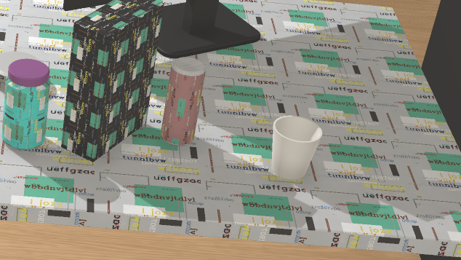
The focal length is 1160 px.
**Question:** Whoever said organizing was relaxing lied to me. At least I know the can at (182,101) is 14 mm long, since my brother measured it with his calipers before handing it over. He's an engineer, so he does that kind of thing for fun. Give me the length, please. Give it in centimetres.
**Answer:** That 14 mm doesn't fit this picture. I'd estimate 14cm.

